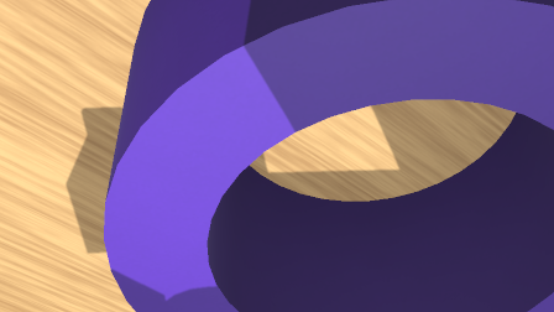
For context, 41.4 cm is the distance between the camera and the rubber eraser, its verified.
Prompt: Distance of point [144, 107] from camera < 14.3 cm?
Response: Yep.

